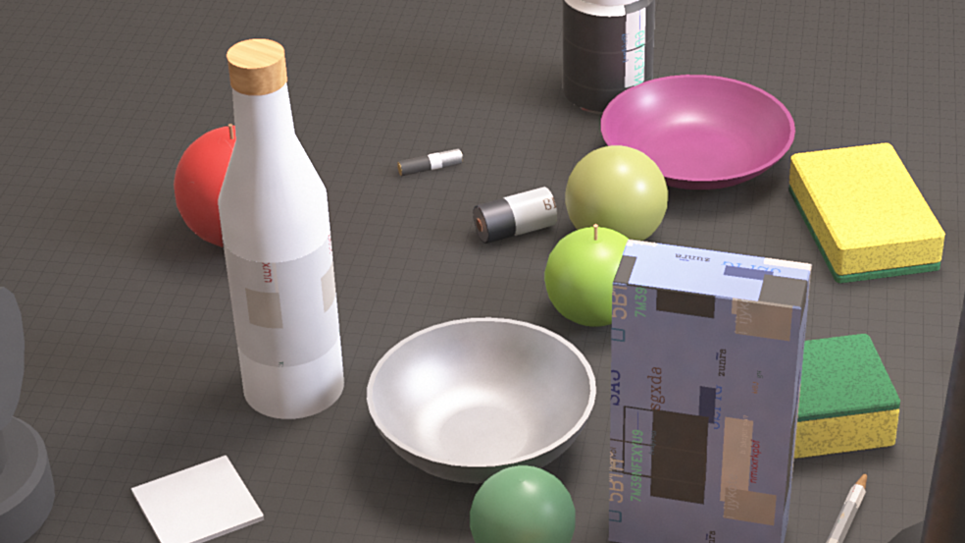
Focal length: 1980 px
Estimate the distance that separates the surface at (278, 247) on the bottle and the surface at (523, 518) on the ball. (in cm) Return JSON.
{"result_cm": 20.7}
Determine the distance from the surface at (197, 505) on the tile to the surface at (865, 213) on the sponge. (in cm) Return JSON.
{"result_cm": 46.9}
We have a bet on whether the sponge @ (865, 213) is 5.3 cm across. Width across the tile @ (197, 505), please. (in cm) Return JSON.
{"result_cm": 5.6}
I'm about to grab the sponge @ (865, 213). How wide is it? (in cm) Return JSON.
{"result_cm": 8}
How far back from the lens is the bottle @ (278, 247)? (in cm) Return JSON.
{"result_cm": 109.3}
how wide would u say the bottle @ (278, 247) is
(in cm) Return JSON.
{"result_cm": 5.8}
